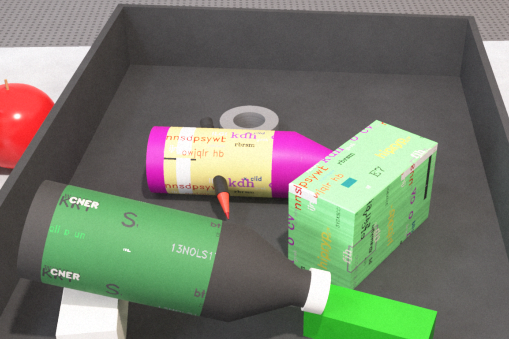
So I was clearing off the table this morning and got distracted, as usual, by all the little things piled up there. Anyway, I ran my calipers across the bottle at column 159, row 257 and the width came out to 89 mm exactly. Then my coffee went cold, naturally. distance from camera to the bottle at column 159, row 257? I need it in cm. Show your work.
Actual span ~ 8.9 cm, as given
Edge pixels: (165, 308), (186, 212)
Span in the image = sqrt((186 - 165)**2 + (308 - 212)**2) = 98 px
Focal length ~ 790 px
Distance = focal length * actual span / span in the image = 790 * 8.9 / 98 = 71.7 cm
